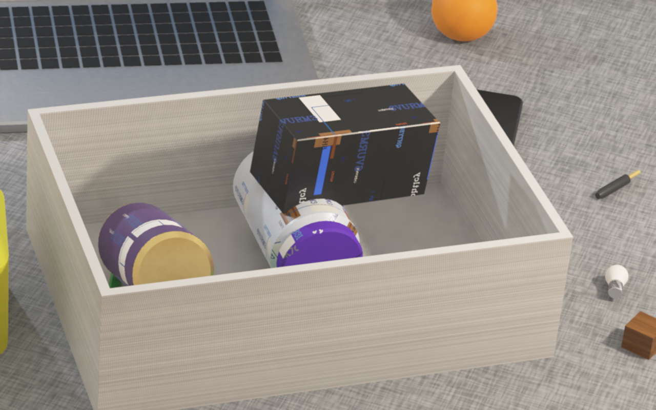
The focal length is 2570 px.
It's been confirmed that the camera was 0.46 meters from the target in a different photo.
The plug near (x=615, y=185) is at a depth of 2.29 meters.
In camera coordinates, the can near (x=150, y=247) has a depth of 1.99 meters.
